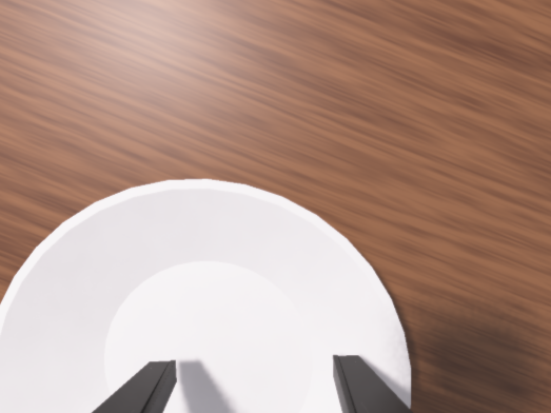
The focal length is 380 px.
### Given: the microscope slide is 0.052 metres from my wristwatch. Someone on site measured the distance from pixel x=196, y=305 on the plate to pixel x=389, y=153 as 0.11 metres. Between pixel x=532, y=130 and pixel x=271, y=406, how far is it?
Straight line: 0.171 metres.

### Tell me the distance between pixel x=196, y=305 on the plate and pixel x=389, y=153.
0.11 metres, as you mentioned.

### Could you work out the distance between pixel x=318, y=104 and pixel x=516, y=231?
It comes to 0.107 metres.

